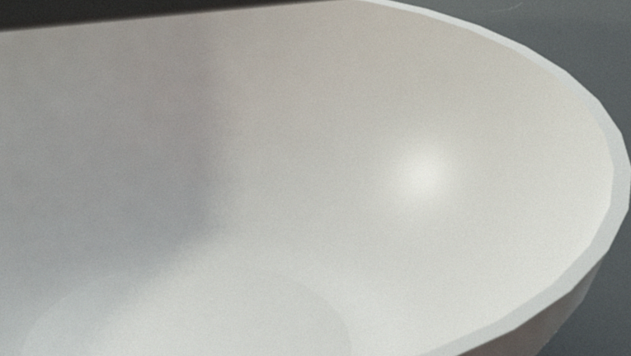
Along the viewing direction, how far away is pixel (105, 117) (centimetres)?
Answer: Around 32.4 centimetres.
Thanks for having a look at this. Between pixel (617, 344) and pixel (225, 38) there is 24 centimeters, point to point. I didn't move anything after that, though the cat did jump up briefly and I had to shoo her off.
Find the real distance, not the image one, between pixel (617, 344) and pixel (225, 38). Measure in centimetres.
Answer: 24 centimetres.
